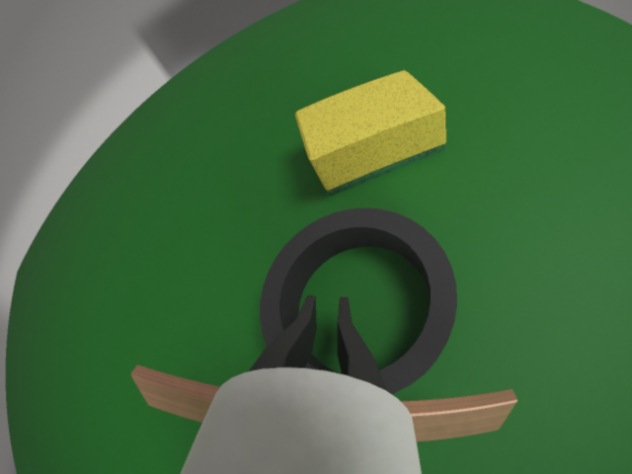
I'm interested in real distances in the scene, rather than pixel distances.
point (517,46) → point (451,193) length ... 9.9 inches
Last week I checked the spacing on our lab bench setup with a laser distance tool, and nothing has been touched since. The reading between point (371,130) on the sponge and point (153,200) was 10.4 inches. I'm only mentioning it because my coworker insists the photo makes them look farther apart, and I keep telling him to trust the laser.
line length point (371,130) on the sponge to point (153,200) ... 10.4 inches
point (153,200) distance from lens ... 11.6 inches
